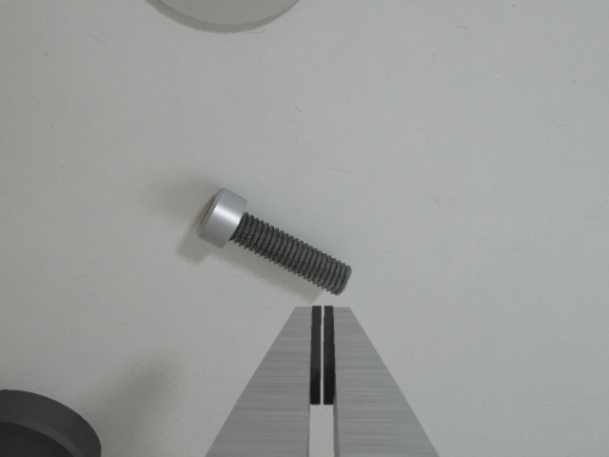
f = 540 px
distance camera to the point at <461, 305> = 0.273 m.
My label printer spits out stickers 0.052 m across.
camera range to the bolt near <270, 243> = 0.242 m.
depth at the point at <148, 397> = 0.324 m.
